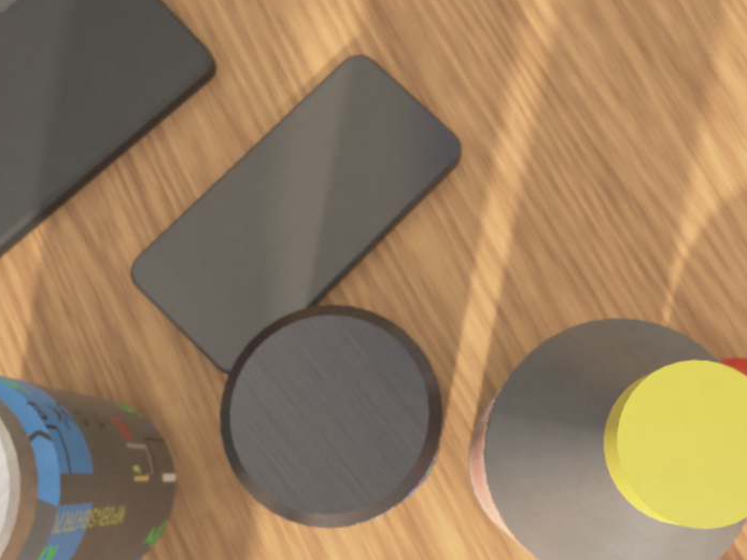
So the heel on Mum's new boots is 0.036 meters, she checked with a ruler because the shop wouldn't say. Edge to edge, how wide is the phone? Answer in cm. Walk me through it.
Distance ≈ 38.4 cm
Edge pixels: (243, 155), (351, 269)
Apparent span = √((351 - 243)² + (269 - 155)²) = 157 px
Focal length ≈ 870 px
Real span = distance · apparent span / focal length = 38.4 · 157 / 870 = 6.9 cm
